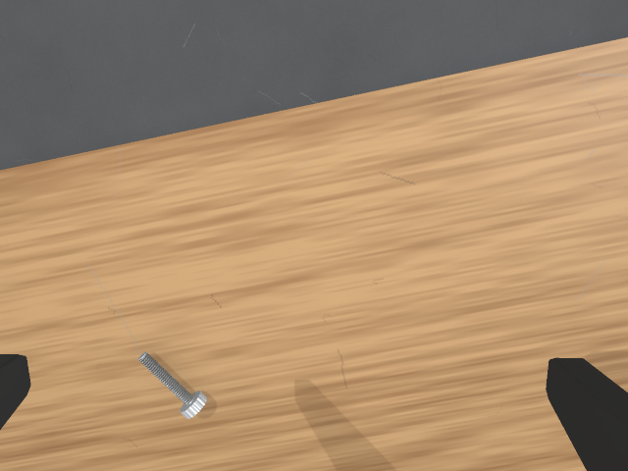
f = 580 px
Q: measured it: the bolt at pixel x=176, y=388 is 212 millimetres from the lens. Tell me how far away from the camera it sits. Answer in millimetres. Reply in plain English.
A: That's given as 212 millimetres.
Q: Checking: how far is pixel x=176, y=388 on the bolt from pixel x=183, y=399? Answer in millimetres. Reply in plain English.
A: I get 5 millimetres.
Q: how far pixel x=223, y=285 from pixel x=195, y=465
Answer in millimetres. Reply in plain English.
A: 79 millimetres
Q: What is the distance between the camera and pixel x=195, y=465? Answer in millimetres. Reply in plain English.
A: The camera is 230 millimetres from pixel x=195, y=465.
